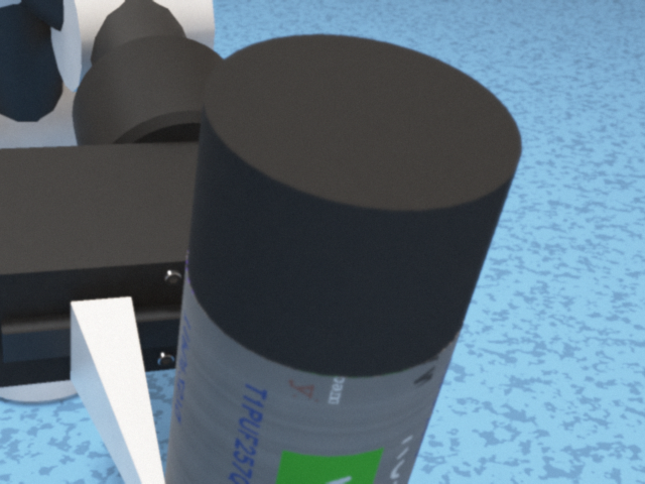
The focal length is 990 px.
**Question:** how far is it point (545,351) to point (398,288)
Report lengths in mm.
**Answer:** 434 mm.

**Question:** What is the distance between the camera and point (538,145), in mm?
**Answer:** 943 mm.

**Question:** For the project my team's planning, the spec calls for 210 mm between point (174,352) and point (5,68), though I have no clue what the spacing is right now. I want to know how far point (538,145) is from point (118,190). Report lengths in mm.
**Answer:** 695 mm.

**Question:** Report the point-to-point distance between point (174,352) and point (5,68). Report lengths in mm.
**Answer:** 206 mm.

